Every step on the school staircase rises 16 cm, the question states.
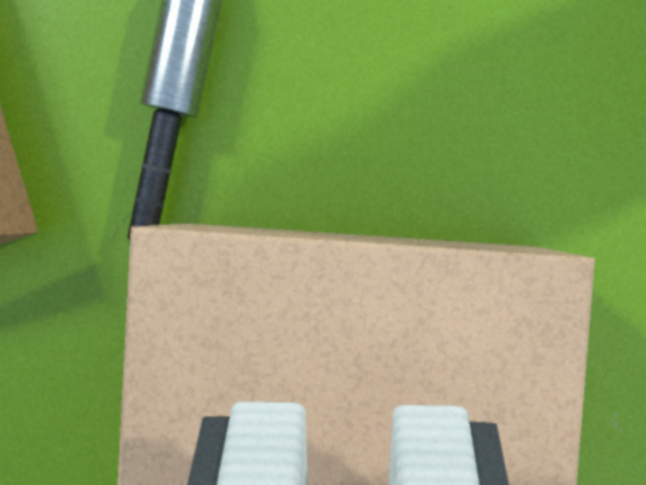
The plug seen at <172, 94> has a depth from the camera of 15 cm.
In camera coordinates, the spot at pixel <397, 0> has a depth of 16 cm.
